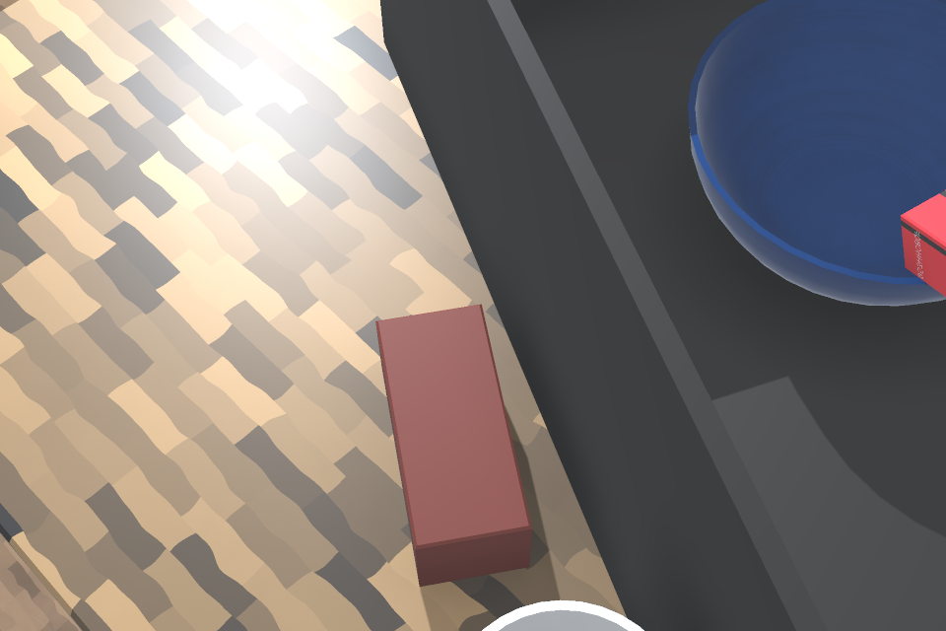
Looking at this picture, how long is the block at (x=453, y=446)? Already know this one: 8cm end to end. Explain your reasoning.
Actual size ≈ 8.0 cm (as stated)
Answer: 8.0 cm
